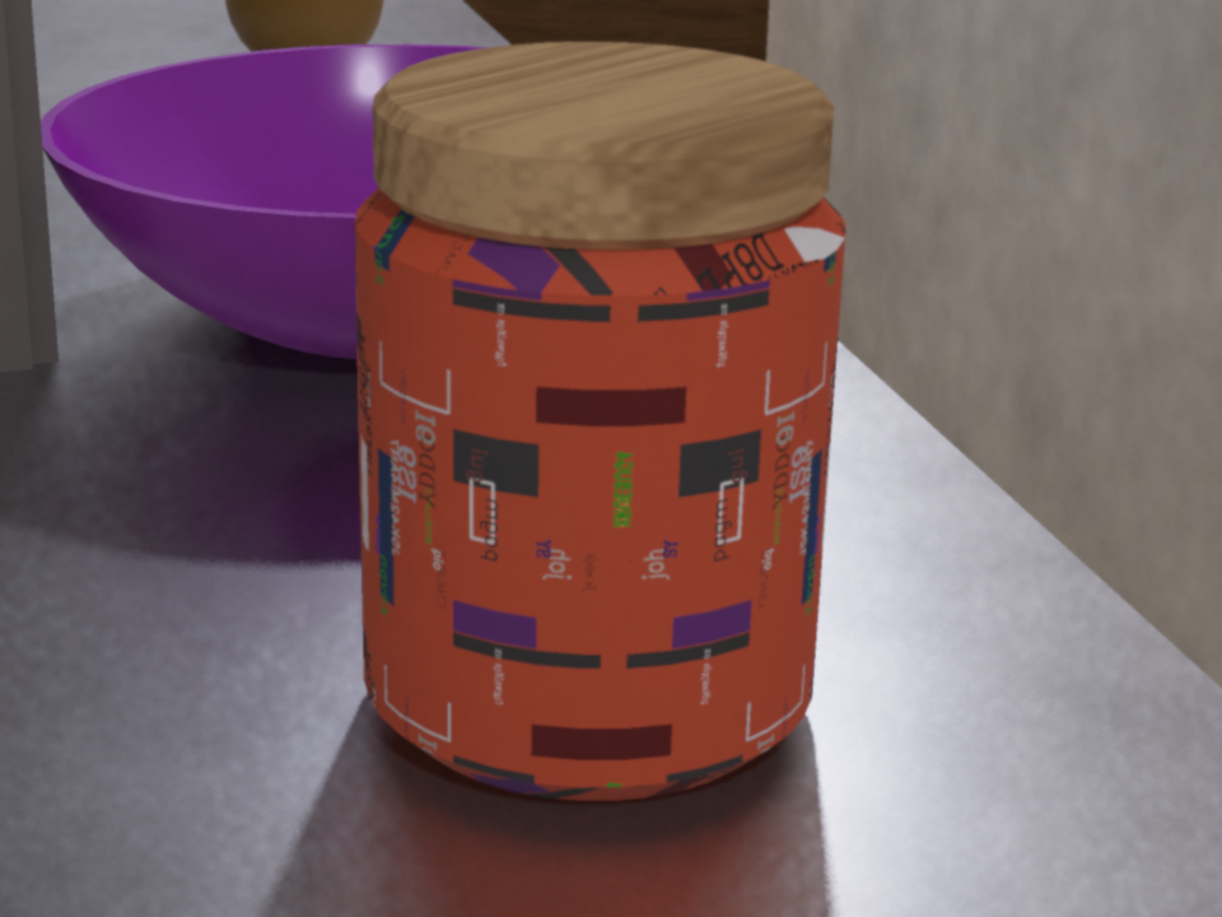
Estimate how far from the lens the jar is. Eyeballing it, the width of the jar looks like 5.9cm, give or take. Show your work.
Actual size ~ 7.1 cm
Edges: (359, 421), (831, 421)
Size in pixels = 831 - 359 = 472 px
Focal length ~ 2190 px
Depth = focal length * actual size / size in pixels = 2190 * 7.1 / 472 = 32.9 cm
